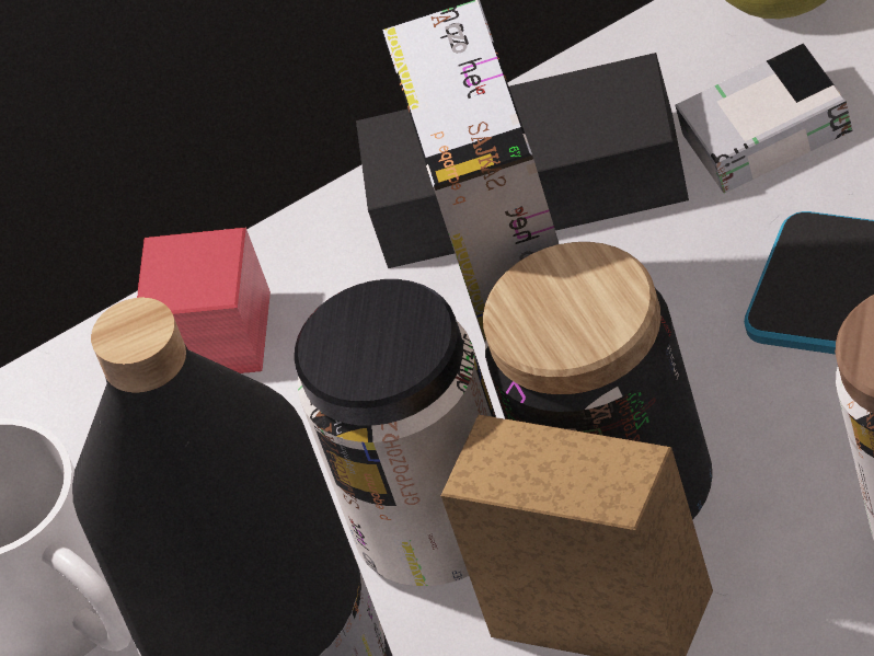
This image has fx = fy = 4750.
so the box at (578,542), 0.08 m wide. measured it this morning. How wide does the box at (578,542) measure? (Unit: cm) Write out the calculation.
Actual size = 8.0 cm (as stated)
So the width is 8.0 cm.
